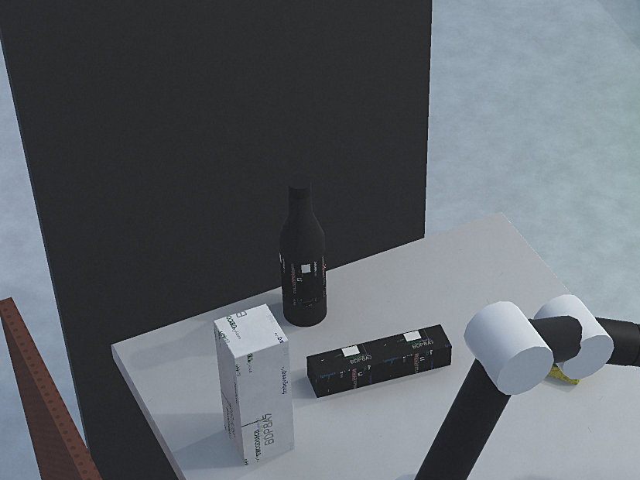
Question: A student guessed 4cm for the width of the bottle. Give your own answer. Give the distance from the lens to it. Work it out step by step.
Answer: Real size: about 5.9 cm
Edge pixels: (279, 251), (324, 249)
Size in the image = sqrt((324 - 279)^2 + (251 - 249)^2) = 45 px
Focal length: about 1520 px
Depth = focal length * real size / size in the image = 1520 * 5.9 / 45 = 199.3 cm
